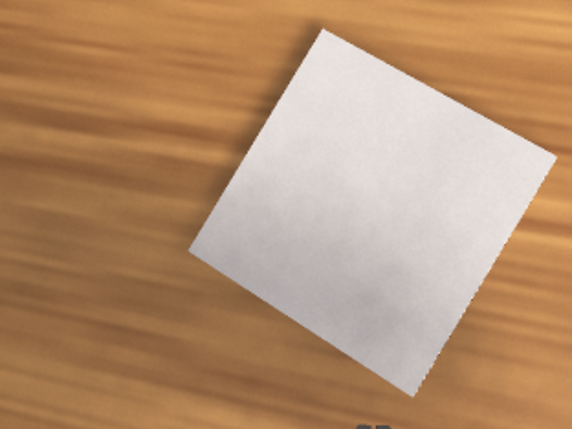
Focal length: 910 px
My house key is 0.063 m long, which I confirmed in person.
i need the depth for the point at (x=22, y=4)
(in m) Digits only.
0.233
